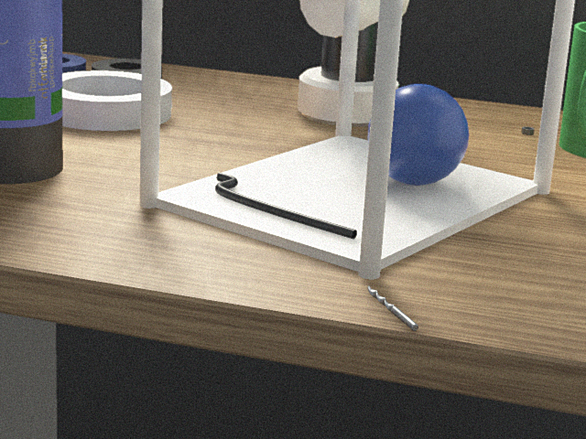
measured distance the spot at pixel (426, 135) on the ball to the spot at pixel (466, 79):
21.7 inches
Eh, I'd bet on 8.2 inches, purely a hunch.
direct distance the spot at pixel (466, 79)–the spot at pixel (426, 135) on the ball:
21.7 inches
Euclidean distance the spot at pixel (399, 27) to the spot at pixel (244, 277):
6.5 inches
